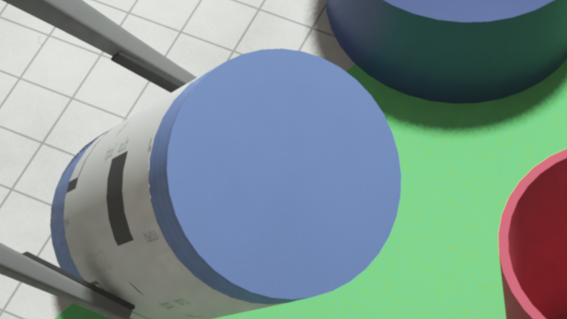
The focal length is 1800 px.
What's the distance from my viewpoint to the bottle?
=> 46 centimeters.
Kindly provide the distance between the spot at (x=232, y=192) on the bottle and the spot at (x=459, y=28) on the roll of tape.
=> 19.8 centimeters.
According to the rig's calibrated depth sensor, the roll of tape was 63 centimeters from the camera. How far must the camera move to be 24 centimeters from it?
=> 39 centimeters.
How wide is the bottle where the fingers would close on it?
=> 6.6 centimeters.
